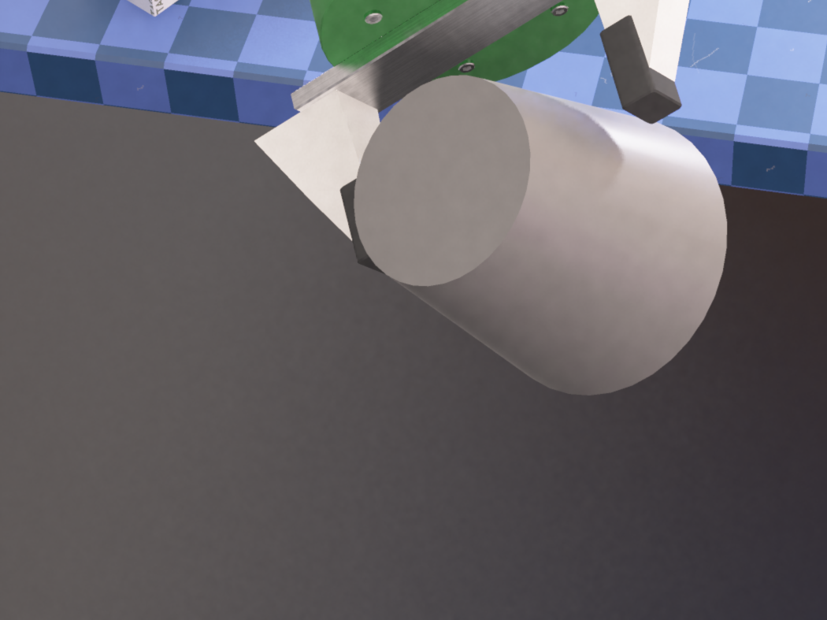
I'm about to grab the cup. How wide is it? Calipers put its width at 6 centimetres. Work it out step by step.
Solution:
Real size = 6.0 cm (your figure)
No estimate is needed, so the answer is 6.0 cm.
